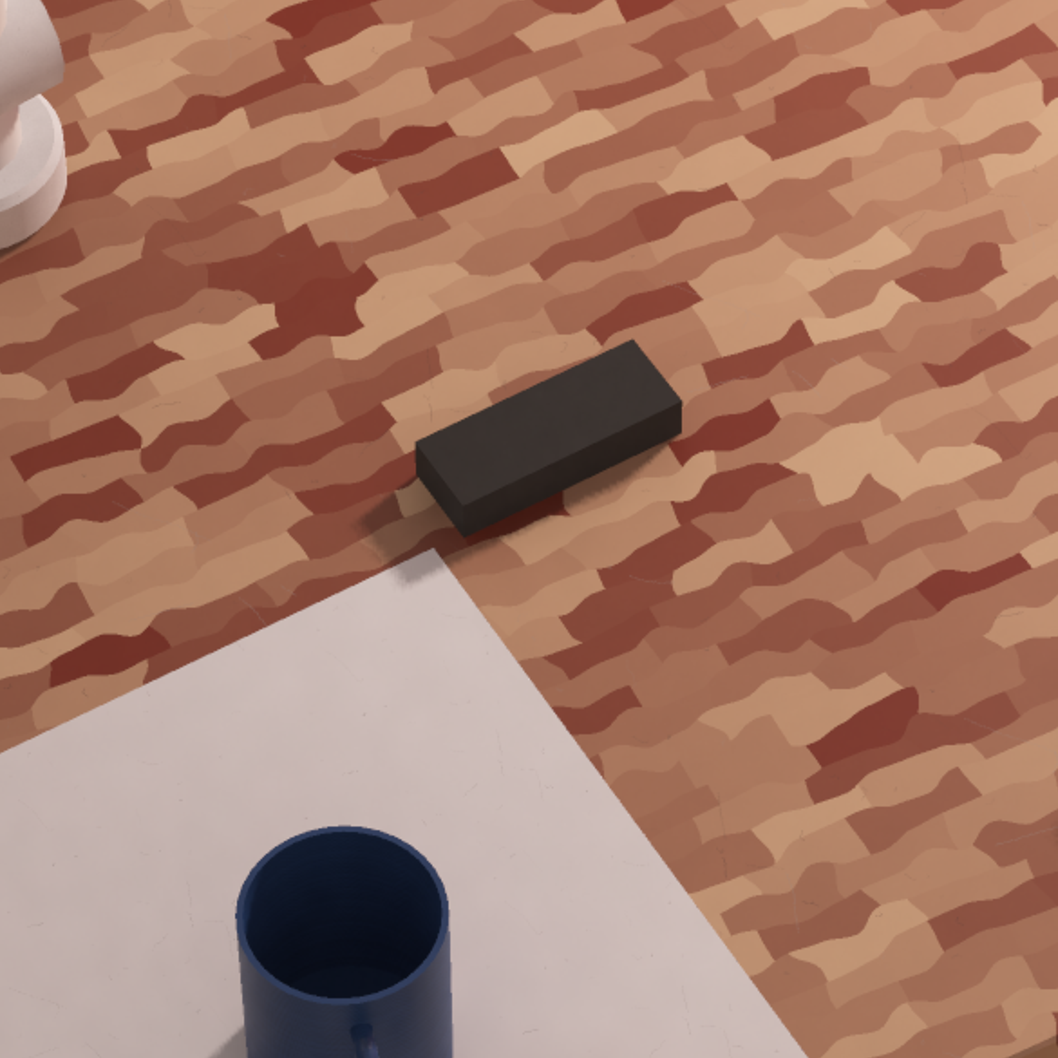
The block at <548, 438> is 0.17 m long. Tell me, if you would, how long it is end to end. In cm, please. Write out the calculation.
Real size ~ 17.0 cm (your figure)
No estimate is needed, so the answer is 17.0 cm.
